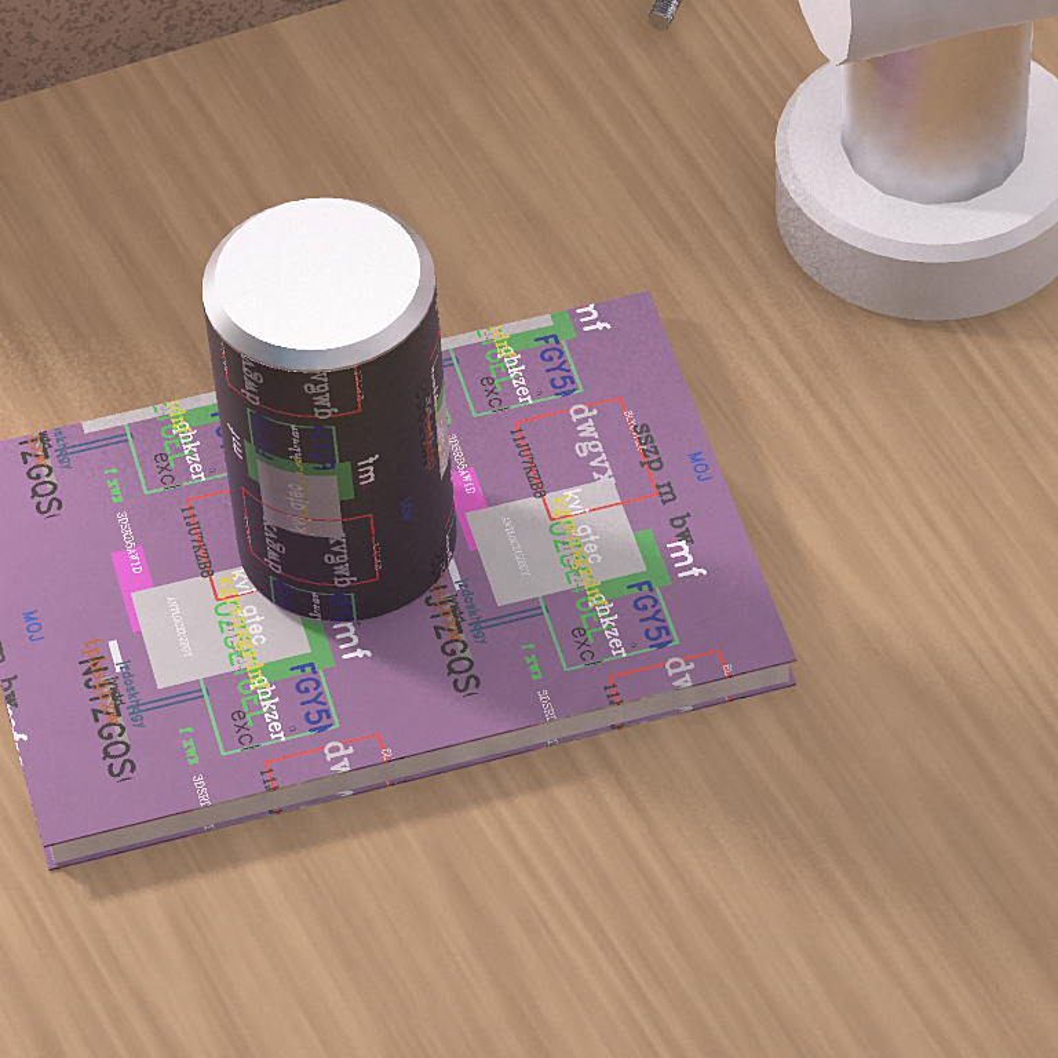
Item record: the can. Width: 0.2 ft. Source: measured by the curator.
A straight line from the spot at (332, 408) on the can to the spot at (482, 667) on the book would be 0.3 ft long.
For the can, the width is 0.2 ft.
